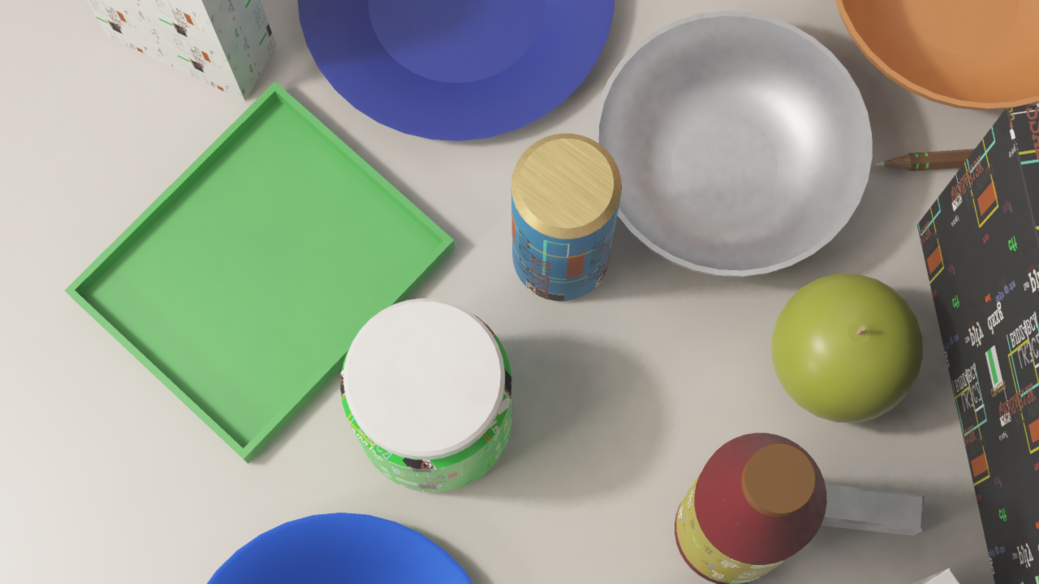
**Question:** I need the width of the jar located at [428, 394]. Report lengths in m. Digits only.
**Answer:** 0.083

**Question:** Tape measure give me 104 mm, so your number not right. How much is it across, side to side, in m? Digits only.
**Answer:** 0.104

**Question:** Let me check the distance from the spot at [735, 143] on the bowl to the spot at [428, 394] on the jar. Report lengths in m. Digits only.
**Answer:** 0.318

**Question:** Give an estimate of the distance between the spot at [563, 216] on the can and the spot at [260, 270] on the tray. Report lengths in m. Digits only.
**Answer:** 0.262

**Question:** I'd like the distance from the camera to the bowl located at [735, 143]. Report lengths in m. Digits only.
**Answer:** 1.258

